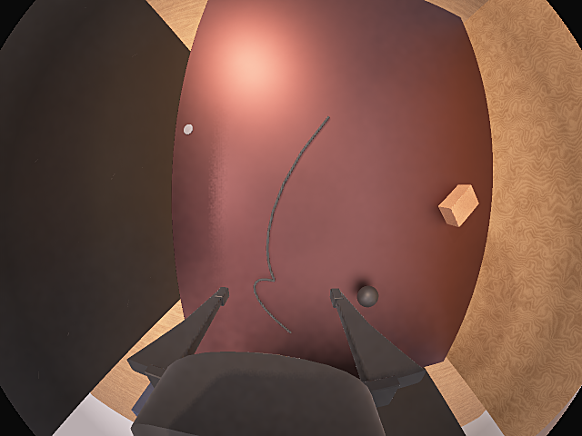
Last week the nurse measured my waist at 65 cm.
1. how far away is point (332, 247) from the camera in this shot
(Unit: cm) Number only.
37.6
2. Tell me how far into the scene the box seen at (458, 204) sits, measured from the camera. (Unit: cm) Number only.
31.3
